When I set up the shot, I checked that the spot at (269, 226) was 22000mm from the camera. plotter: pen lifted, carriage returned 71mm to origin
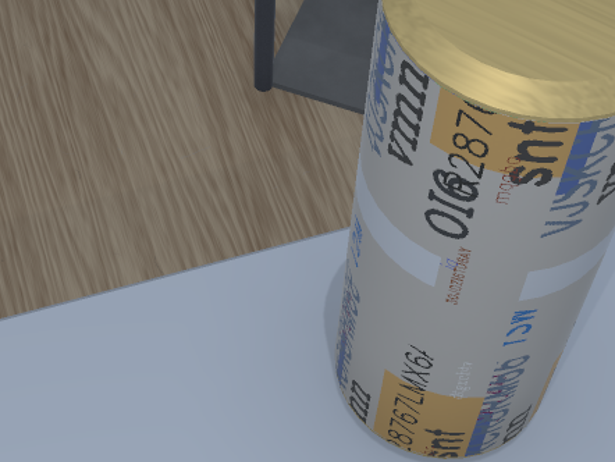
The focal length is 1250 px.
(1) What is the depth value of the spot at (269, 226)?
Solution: About 1164mm, going by the photo. Is 22000mm a typo?
